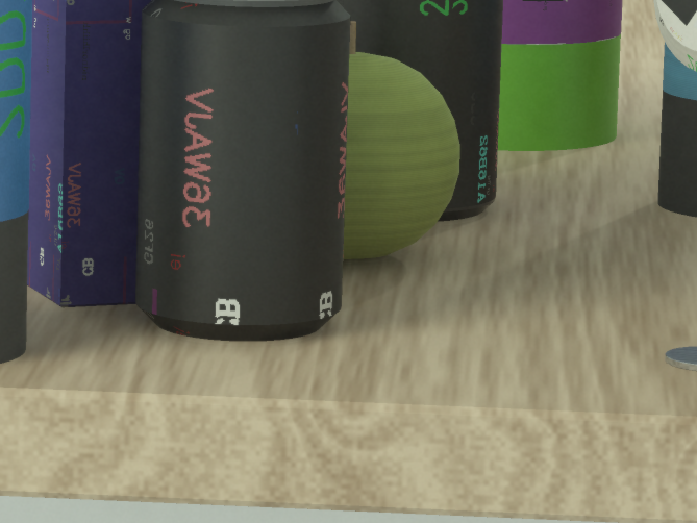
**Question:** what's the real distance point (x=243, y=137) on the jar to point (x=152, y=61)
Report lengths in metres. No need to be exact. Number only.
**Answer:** 0.04

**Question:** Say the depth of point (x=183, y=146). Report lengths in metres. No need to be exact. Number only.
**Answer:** 1.13

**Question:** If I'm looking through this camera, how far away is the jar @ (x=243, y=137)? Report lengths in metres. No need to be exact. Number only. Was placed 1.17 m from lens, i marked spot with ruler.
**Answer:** 1.17

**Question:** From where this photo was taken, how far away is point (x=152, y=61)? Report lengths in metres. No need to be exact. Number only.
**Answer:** 1.18

